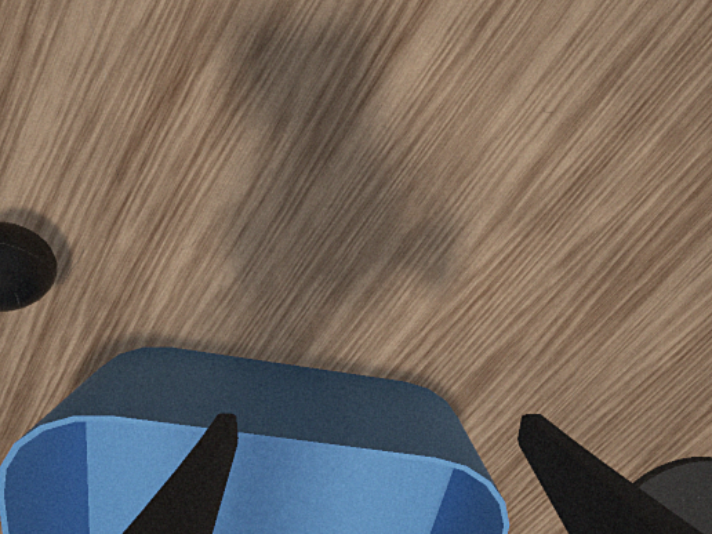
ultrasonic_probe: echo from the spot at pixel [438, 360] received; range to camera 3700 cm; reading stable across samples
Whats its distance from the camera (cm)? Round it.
I think there's been a mix-up: it looks like 20 cm, not 3700 cm.
